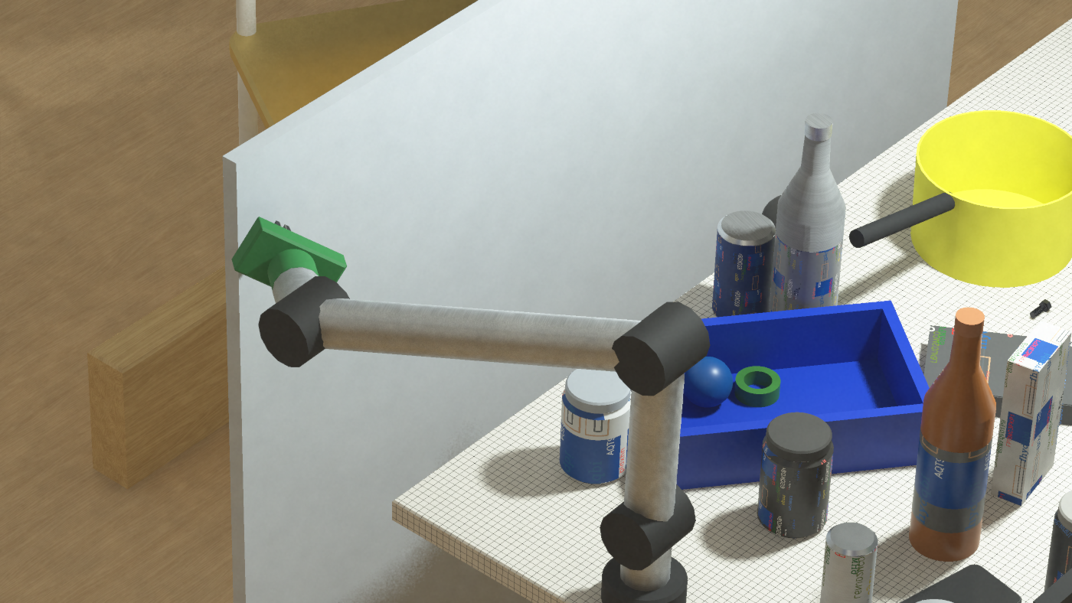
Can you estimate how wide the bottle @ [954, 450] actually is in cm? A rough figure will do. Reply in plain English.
The bottle @ [954, 450] has a width of 7 cm.
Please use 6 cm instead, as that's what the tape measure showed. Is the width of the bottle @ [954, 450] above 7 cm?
No
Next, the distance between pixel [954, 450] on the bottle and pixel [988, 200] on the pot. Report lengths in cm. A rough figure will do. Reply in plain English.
The direct distance between pixel [954, 450] on the bottle and pixel [988, 200] on the pot works out to 55 cm.
